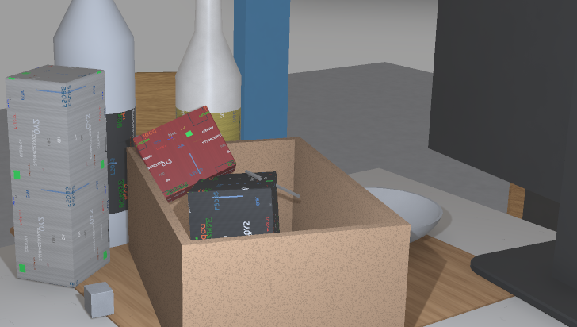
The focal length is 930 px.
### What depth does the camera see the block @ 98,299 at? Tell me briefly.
The camera is separated from the block @ 98,299 by 0.88 m.

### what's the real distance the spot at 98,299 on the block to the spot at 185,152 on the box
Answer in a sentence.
As the crow flies, the spot at 98,299 on the block to the spot at 185,152 on the box is 0.18 m.

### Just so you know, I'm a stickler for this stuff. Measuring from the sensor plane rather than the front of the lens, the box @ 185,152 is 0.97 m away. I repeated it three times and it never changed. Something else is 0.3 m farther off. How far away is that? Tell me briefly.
It works out to 1.27 m.

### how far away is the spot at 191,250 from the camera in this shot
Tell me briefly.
The camera depth at the spot at 191,250 is 0.75 m.

